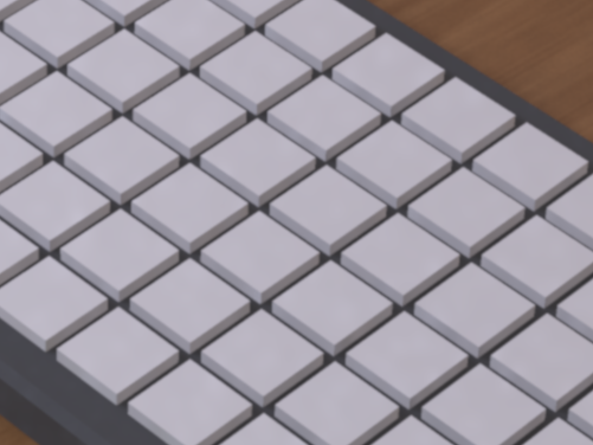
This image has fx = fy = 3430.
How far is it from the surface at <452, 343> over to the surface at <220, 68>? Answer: about 86 mm
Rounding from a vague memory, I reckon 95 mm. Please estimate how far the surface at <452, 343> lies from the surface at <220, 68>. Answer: about 86 mm
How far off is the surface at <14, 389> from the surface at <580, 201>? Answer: about 119 mm
